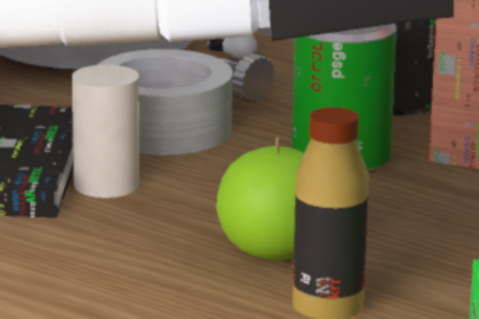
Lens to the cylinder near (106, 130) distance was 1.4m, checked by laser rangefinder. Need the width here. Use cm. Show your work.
Depth ≈ 140.0 cm (given)
Opposite edges: (73, 131), (138, 131)
Apparent size = 138 - 73 = 65 px
Focal length ≈ 2010 px
Actual size = depth · apparent size / focal length = 140.0 · 65 / 2010 = 4.5 cm
